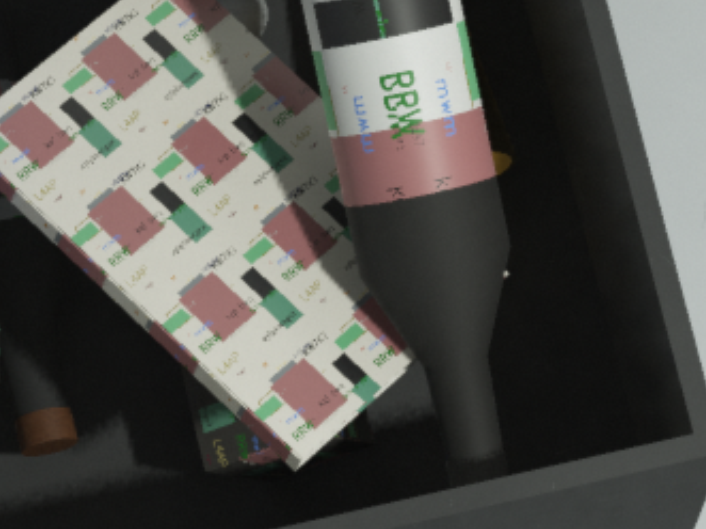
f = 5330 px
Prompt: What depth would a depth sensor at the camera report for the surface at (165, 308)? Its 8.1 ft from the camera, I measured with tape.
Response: 8.1 ft

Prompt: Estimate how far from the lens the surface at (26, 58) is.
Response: around 8.8 ft

